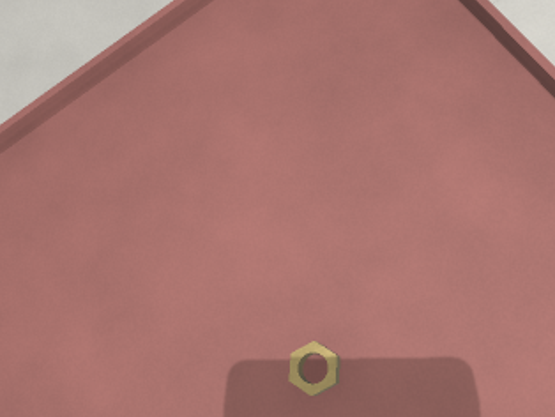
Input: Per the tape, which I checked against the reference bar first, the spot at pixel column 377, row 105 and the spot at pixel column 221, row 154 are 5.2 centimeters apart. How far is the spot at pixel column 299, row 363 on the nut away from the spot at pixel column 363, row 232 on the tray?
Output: 4.3 centimeters
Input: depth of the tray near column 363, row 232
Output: 16.9 centimeters
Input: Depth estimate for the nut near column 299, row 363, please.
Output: 15.6 centimeters
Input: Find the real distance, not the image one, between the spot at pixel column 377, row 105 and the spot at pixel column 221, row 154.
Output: 5.2 centimeters
